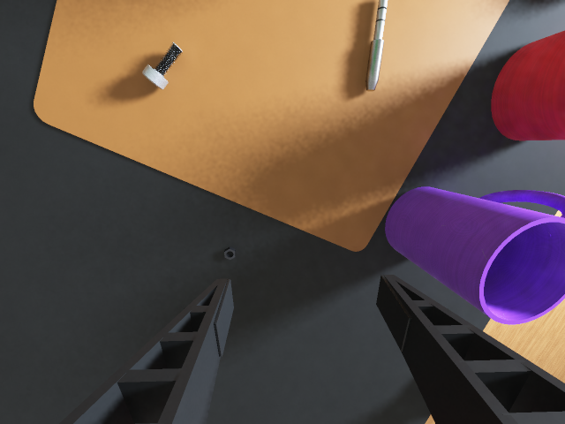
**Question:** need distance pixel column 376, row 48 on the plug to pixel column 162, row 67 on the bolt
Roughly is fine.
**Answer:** 6 inches

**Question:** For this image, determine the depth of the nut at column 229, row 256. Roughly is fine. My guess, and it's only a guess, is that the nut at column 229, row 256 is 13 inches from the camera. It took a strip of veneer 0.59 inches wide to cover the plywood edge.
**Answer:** 8 inches

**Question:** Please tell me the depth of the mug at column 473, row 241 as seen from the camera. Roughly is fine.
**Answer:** 6 inches

